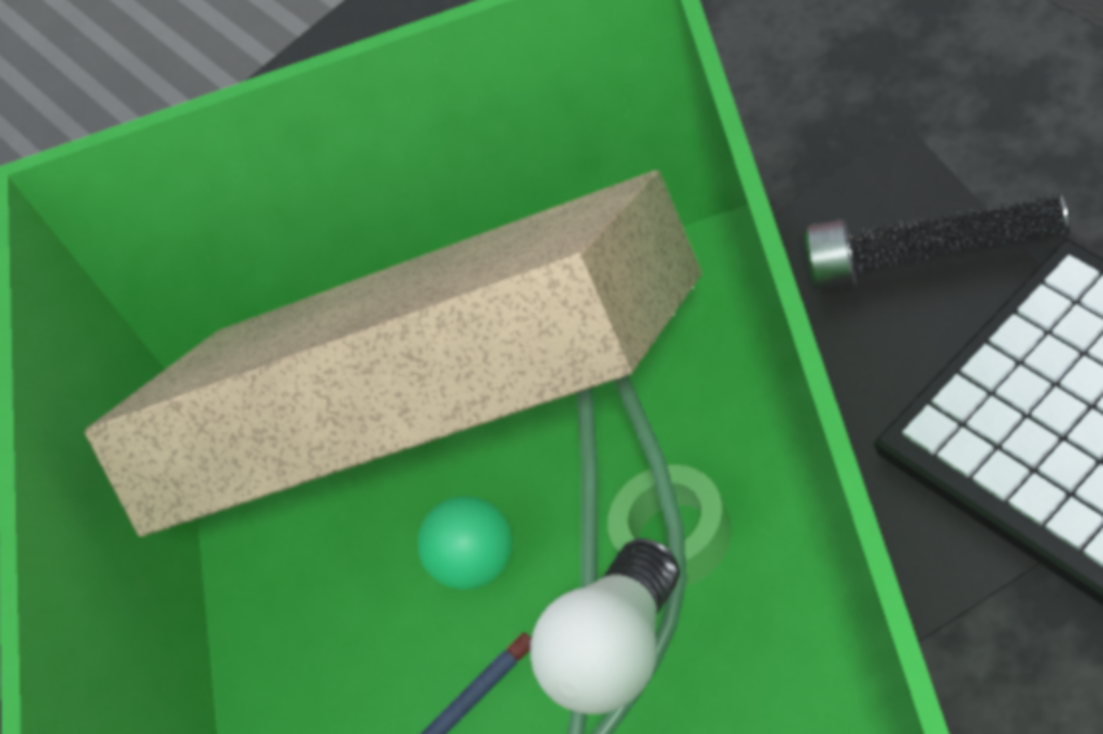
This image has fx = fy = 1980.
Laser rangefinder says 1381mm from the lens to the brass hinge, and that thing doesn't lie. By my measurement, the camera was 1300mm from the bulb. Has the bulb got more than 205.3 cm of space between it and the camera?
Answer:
no
